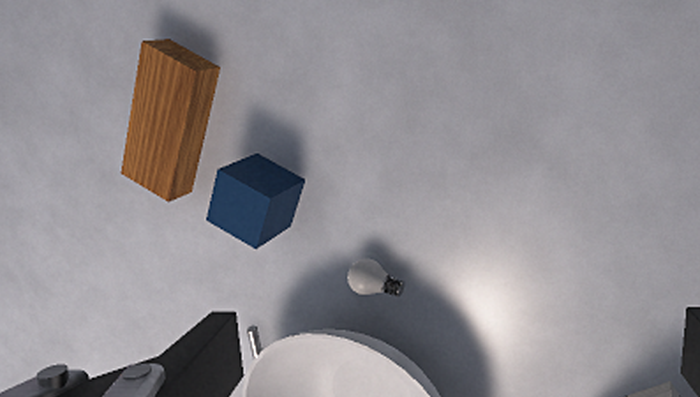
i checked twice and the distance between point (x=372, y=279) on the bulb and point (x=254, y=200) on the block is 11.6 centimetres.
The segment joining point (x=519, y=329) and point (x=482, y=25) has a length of 24.7 centimetres.
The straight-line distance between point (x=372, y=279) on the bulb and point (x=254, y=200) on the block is 11.6 centimetres.
